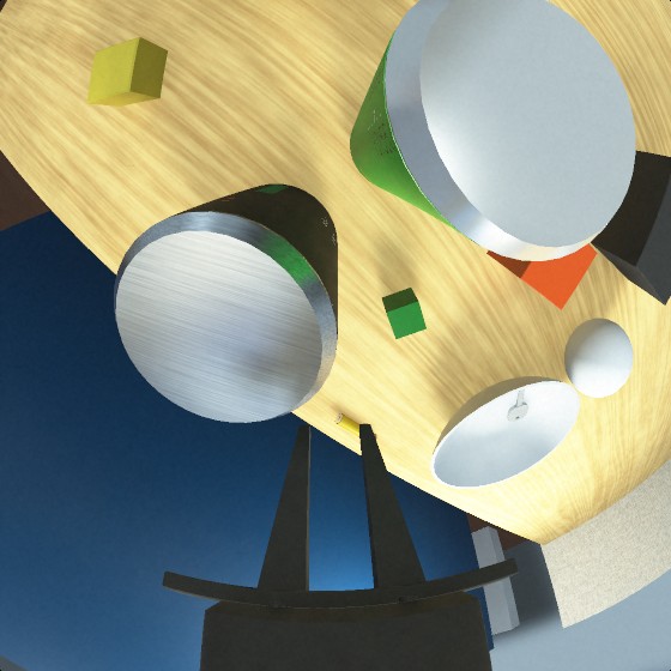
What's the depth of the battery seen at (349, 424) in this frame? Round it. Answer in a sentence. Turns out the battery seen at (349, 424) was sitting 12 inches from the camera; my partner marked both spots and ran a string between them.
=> The battery seen at (349, 424) sits 12 inches from the camera.
